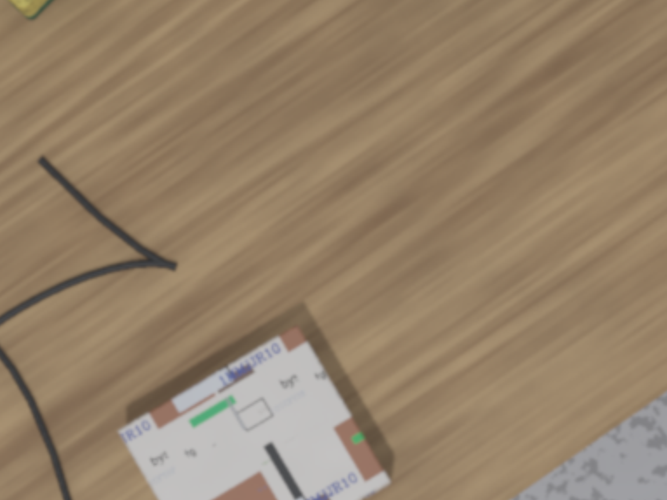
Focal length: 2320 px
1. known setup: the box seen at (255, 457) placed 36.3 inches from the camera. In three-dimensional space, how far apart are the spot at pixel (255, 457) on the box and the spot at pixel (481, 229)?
About 5.3 inches.
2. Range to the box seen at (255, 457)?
36.3 inches.
